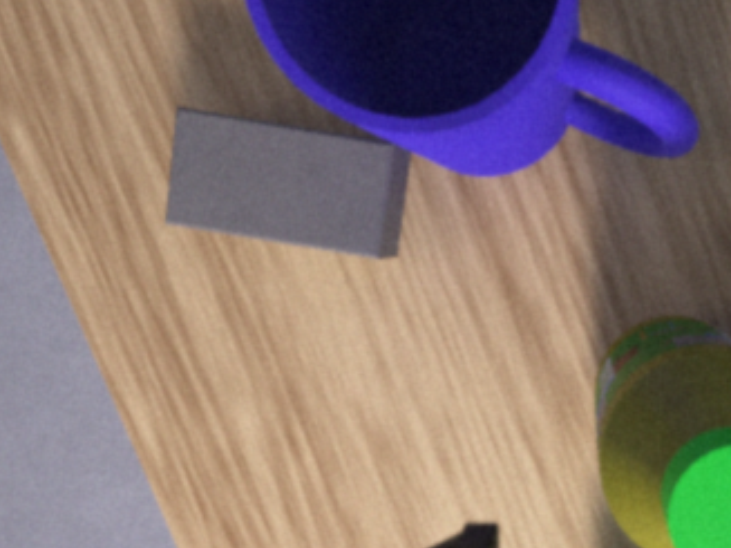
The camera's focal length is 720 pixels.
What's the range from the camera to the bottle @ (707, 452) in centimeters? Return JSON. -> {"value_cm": 12.7}
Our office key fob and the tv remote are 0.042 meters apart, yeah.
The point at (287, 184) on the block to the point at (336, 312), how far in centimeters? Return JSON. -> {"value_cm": 5}
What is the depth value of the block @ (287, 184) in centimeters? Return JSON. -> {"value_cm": 24.3}
